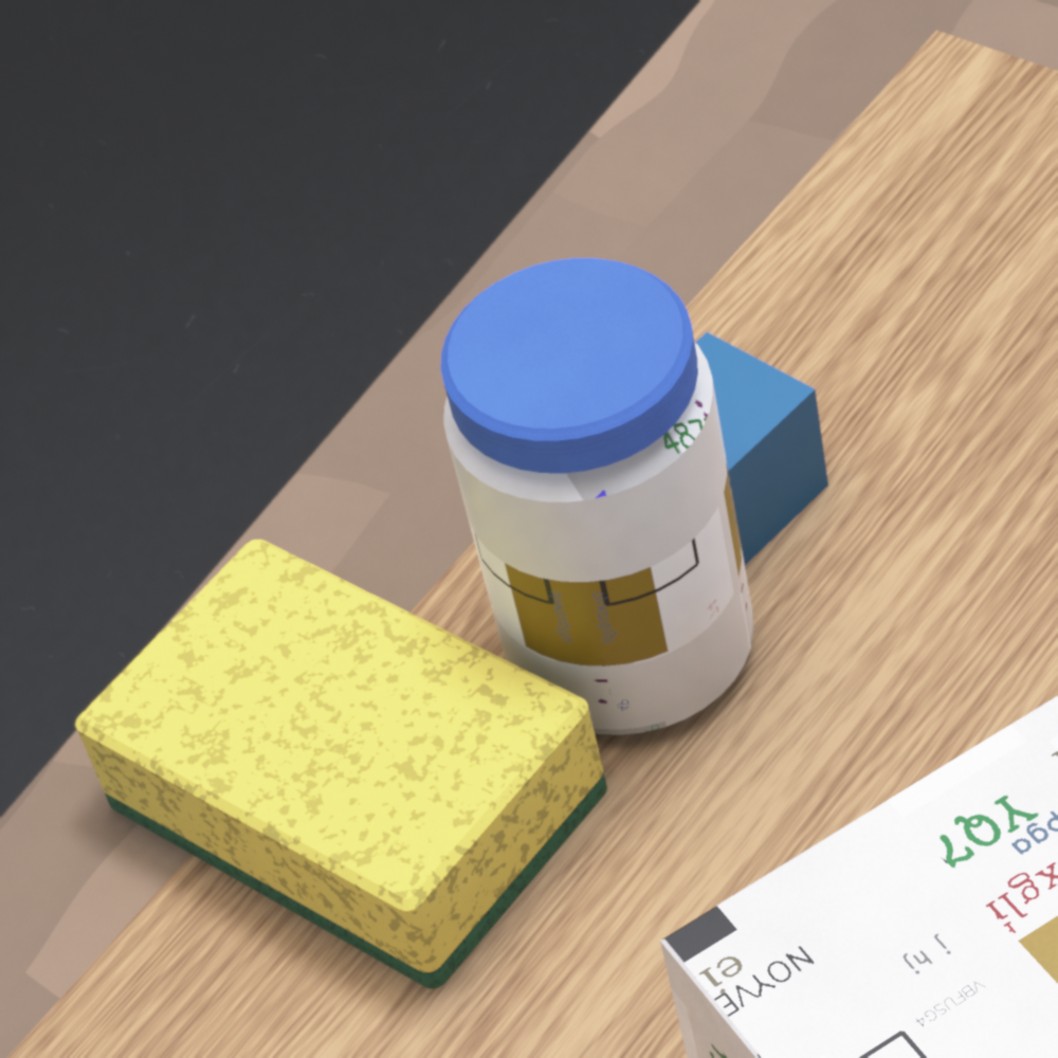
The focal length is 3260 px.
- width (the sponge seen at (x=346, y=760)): 7.8 centimetres
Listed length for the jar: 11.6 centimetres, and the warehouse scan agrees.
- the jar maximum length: 11.6 centimetres
